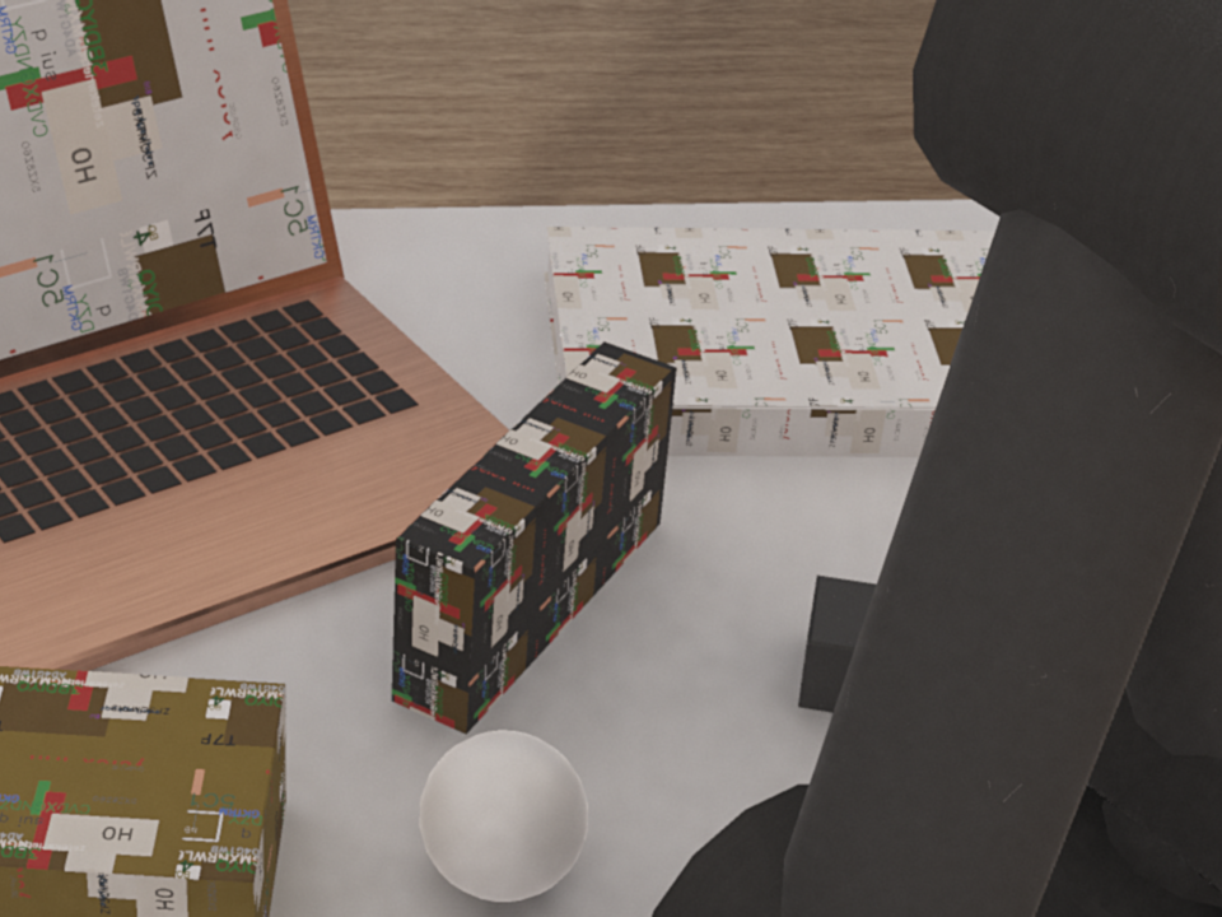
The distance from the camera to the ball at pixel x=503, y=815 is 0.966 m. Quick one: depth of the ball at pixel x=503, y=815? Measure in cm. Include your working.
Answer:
Depth ≈ 96.6 cm (from the question)
There's nothing to calculate: the depth is 96.6 cm.
